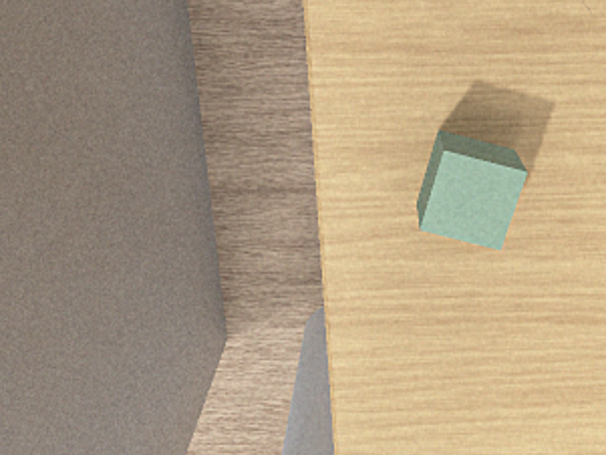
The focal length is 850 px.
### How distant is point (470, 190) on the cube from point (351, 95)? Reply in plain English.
About 60mm.

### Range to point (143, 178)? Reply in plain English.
About 817mm.

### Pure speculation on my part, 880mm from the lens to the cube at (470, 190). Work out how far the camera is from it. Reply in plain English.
The camera is 300mm from the cube at (470, 190).

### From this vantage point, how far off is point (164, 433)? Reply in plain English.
Looks like 846mm.

